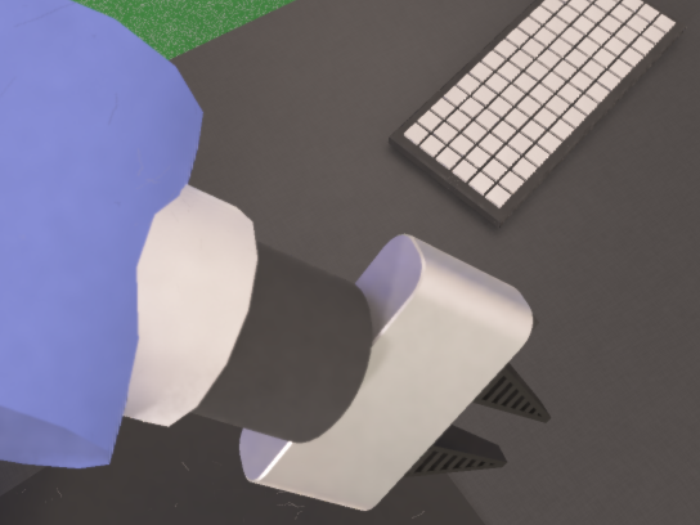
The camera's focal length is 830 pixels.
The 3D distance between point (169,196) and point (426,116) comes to 536 millimetres.
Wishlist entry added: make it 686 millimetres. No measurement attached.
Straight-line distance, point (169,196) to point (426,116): 536 millimetres.
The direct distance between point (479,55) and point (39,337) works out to 662 millimetres.
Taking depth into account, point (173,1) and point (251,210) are 1083 millimetres apart.
